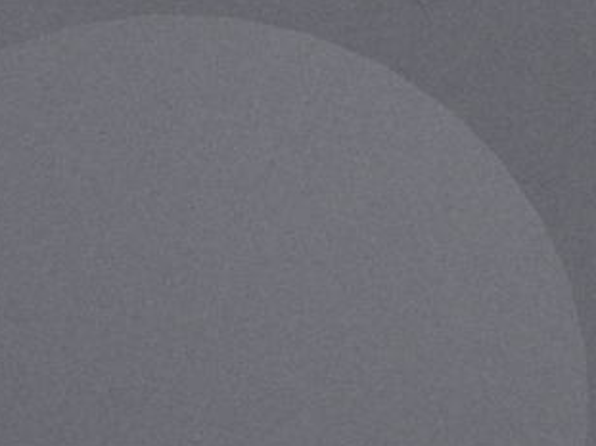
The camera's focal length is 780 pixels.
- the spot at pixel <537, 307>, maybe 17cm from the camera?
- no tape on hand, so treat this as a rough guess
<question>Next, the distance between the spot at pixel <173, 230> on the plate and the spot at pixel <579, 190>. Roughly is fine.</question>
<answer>Roughly 7cm.</answer>
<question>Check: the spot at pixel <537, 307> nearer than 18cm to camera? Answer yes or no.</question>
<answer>yes</answer>
